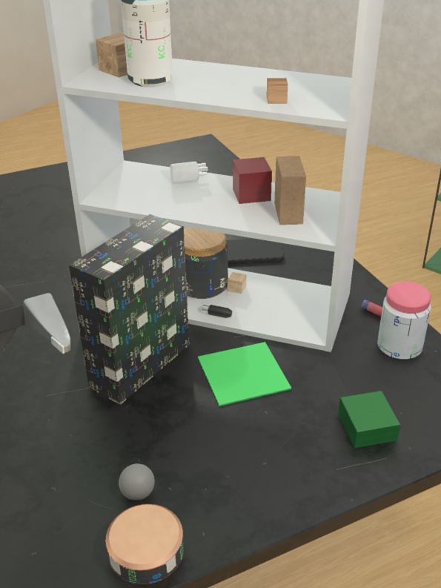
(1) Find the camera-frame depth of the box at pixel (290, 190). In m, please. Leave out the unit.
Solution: 0.999
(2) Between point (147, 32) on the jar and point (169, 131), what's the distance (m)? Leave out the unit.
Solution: 3.077
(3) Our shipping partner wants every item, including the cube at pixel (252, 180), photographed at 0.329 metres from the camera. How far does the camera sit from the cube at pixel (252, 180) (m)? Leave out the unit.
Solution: 1.064
